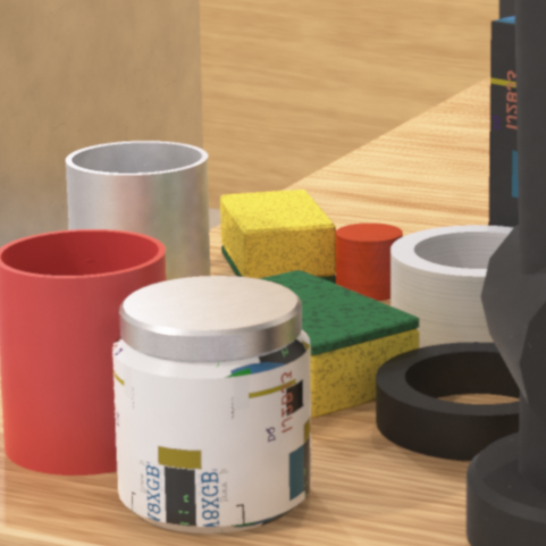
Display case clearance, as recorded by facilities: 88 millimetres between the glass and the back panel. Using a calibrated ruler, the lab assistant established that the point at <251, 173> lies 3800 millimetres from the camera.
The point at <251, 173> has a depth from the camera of 3800 millimetres.
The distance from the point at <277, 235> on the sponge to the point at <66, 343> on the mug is 289 millimetres.
